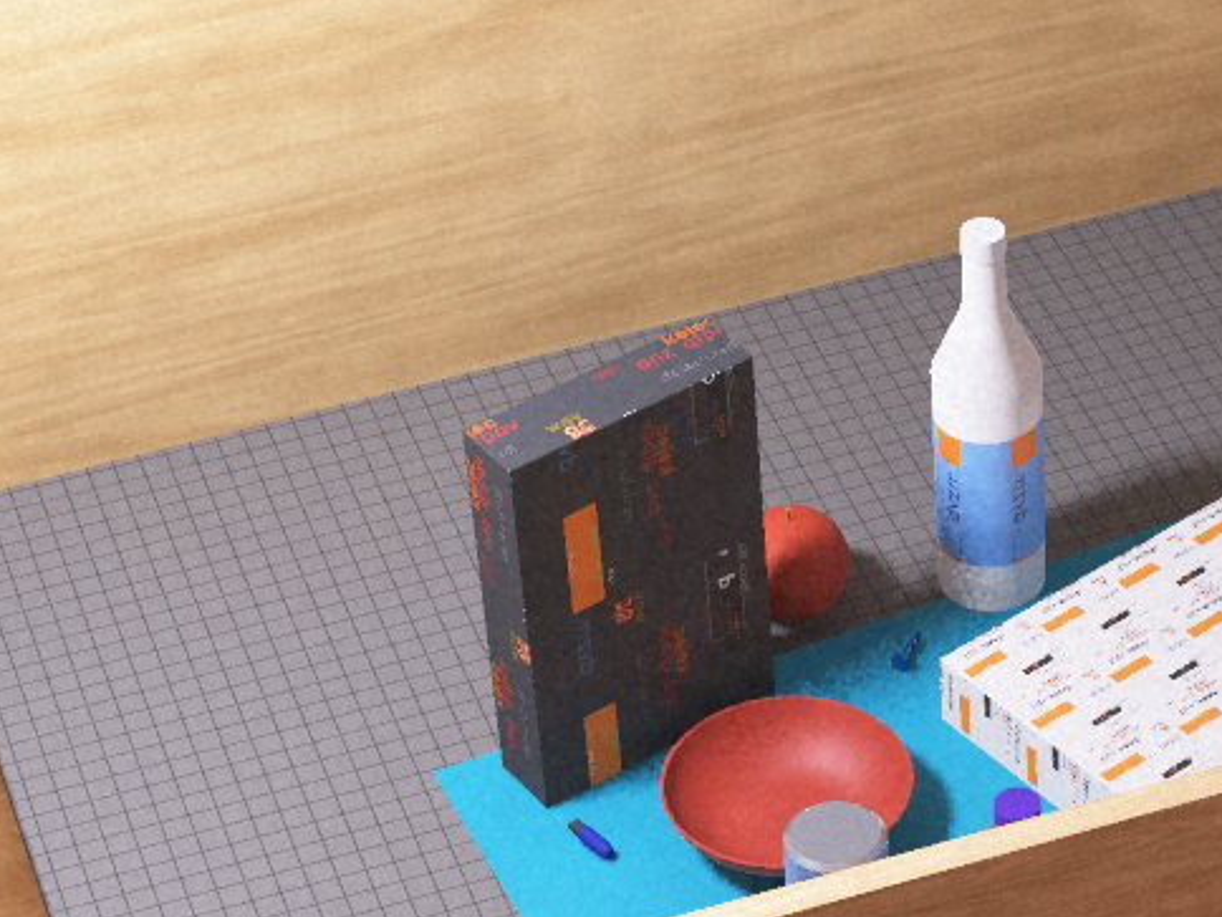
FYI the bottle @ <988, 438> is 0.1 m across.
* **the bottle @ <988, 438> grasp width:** 0.1 m
